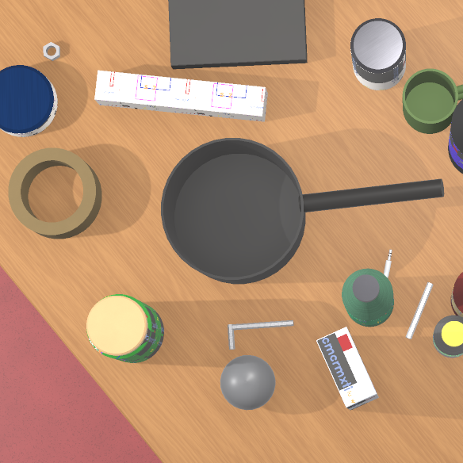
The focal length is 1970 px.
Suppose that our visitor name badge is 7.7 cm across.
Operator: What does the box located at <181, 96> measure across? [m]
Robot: About 0.04 meters
